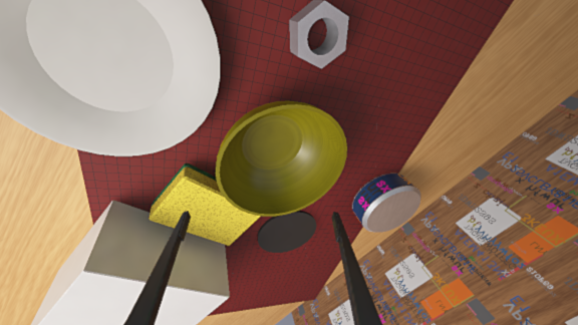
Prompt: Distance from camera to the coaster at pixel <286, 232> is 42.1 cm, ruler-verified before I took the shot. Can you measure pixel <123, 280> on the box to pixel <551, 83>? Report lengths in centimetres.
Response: It comes to 67.3 cm.

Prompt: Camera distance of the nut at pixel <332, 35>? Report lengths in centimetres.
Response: That's 24.1 cm.

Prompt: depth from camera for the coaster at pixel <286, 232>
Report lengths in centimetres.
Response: The answer is 42.1 cm.

